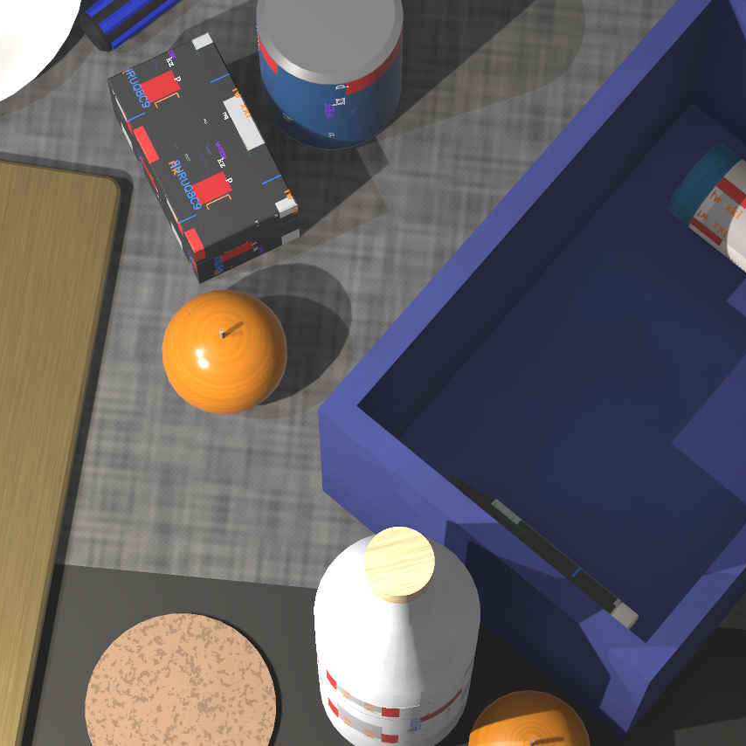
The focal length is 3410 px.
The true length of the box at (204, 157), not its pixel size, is 0.1 m.
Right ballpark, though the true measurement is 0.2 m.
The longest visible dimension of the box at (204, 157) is 0.2 m.
